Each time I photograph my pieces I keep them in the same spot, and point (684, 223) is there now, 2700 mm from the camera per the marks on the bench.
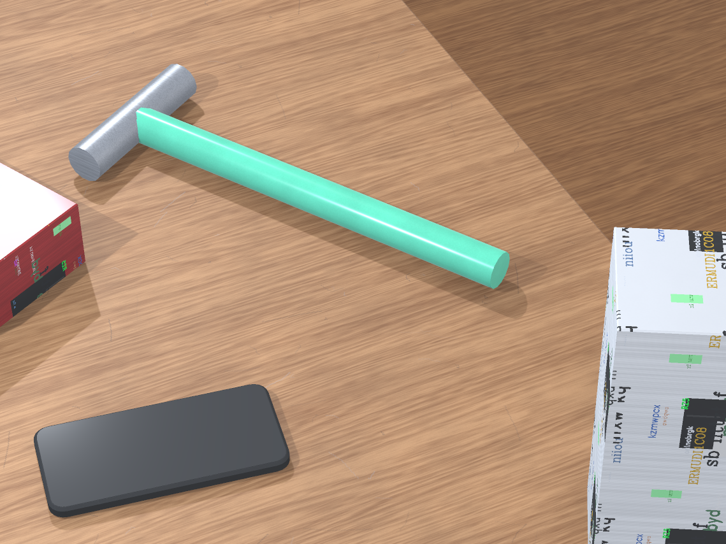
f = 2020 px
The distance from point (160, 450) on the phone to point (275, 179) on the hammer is 237 mm.
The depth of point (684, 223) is 2700 mm.
